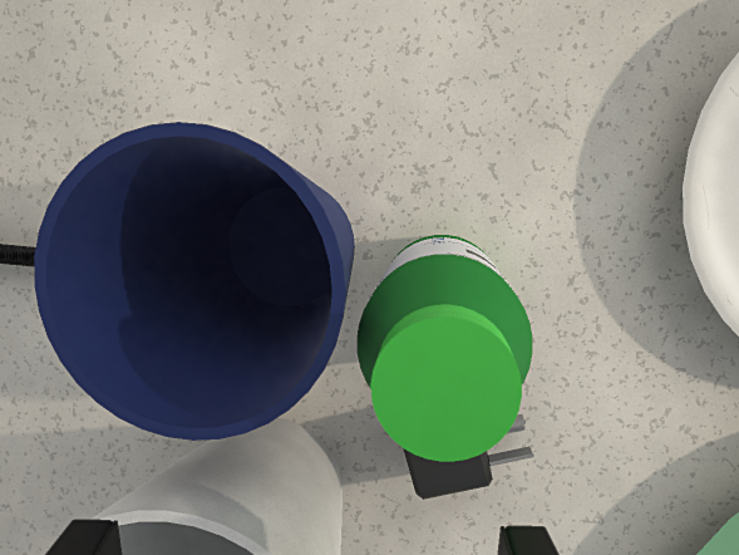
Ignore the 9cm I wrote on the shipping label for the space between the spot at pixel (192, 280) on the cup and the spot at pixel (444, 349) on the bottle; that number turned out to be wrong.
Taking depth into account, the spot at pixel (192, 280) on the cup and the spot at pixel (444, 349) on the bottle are 12cm apart.
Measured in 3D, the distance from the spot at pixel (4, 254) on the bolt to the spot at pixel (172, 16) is 11cm.
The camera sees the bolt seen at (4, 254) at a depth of 24cm.
